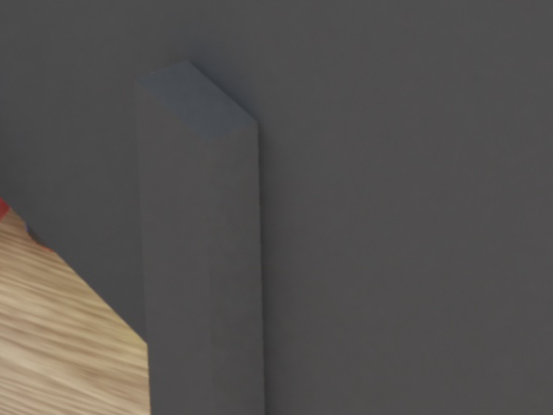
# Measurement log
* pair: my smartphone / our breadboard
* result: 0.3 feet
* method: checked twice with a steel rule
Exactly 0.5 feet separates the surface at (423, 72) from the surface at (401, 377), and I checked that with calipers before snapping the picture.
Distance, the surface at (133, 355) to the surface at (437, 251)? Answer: 1.5 feet
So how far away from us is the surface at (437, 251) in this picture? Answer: 4.5 feet
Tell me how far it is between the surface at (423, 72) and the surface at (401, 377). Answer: 0.5 feet
